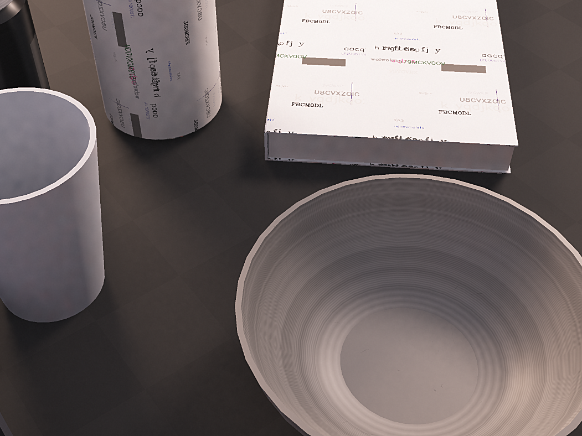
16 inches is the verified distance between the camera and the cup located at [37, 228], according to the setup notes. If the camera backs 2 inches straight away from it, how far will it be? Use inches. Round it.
18 inches.
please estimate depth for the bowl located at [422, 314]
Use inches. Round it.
19 inches.
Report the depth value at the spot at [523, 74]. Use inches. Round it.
25 inches.
